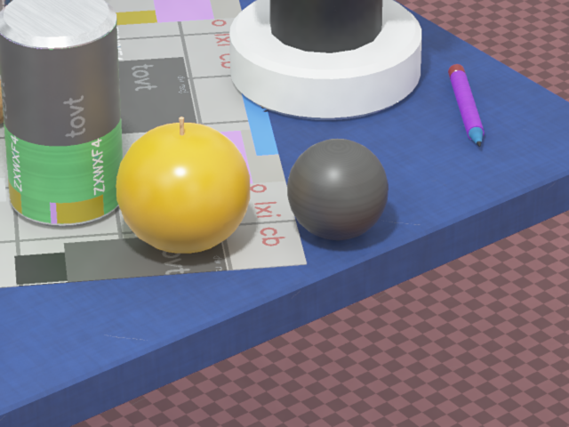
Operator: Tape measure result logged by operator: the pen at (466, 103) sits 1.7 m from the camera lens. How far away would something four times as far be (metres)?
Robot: 6.8 m.
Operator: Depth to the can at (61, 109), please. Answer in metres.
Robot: About 1.53 m.
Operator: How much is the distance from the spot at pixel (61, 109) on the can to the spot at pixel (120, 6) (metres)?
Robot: About 0.34 m.
